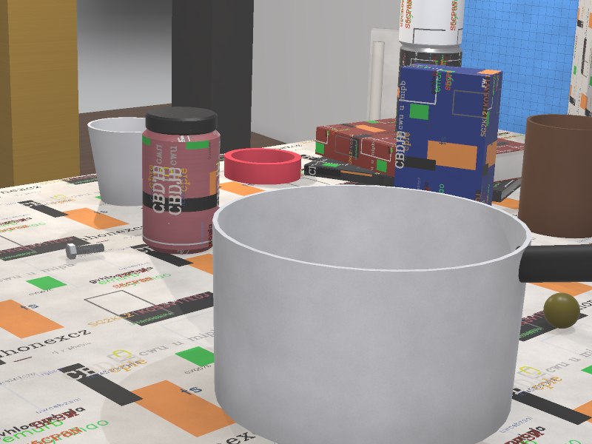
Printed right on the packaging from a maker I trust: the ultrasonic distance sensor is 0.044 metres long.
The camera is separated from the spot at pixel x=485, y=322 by 0.632 metres.
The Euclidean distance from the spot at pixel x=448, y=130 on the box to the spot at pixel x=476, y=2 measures 0.674 metres.
